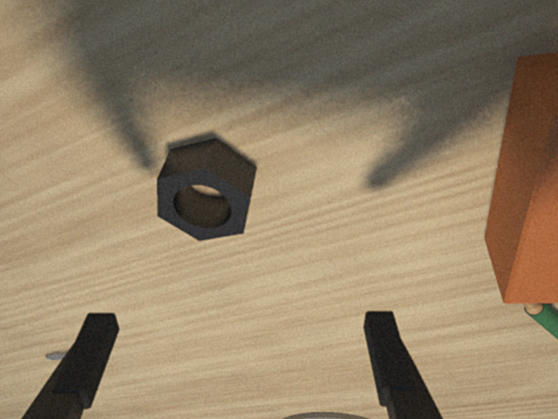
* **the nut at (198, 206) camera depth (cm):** 17.2
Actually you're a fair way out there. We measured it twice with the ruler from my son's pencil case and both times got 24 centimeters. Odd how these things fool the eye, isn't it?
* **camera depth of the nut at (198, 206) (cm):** 24
